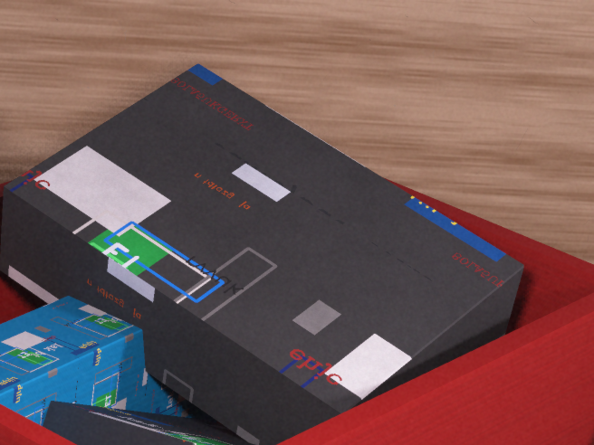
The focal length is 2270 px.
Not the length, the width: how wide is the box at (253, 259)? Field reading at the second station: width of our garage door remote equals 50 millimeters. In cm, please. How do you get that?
Distance ≈ 118.5 cm
Opposite edges: (59, 151), (420, 374)
Size in pixels = √((420 − 59)² + (374 − 151)²) = 424 px
True size = distance × size in pixels ÷ focal length = 118.5 × 424 ÷ 2270 = 22.1 cm
